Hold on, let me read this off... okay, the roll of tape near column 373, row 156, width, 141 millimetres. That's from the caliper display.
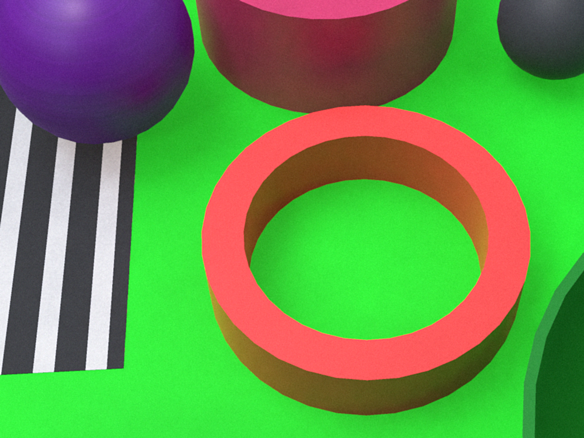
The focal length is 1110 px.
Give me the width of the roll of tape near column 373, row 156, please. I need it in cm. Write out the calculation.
True size = 14.1 cm (given)
Answer: 14.1 cm
